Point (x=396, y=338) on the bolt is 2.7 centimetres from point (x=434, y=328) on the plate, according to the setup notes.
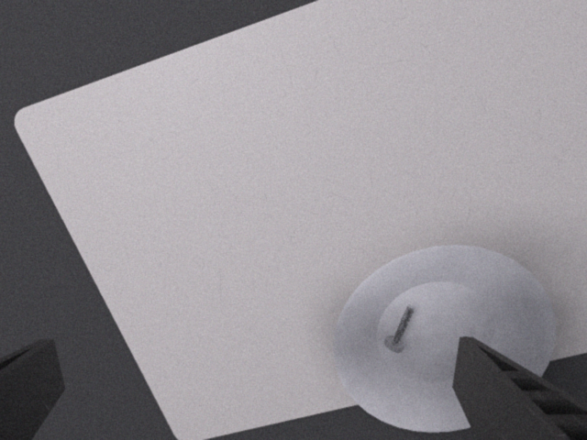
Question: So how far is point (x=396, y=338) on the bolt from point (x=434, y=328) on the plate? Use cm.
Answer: 2.7 centimetres

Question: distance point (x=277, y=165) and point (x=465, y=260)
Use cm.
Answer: 12.2 centimetres

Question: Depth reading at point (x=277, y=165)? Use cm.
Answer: 21.2 centimetres

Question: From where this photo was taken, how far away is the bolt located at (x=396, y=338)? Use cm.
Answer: 23.1 centimetres

